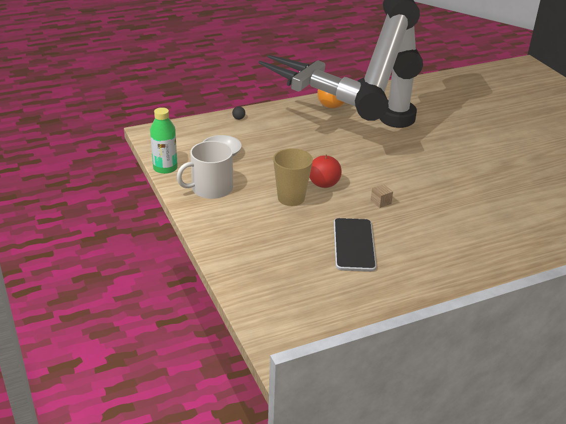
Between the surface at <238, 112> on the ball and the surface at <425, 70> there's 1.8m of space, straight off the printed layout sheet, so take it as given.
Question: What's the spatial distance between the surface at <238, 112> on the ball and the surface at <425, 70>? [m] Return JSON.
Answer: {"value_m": 1.8}

